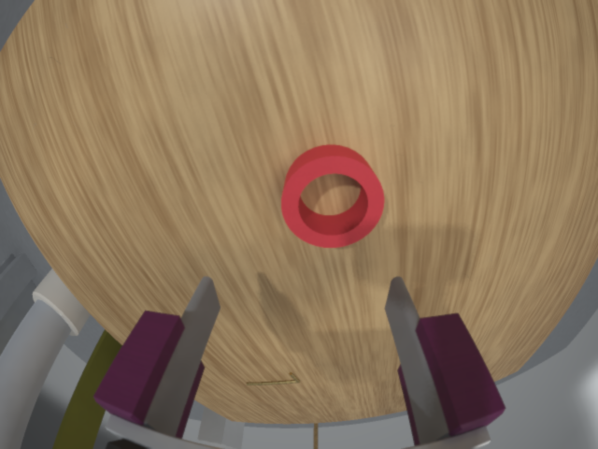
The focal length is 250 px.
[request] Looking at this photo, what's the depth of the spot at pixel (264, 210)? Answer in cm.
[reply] Around 14 cm
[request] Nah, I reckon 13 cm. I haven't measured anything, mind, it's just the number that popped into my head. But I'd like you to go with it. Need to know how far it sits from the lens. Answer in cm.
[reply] Around 14 cm
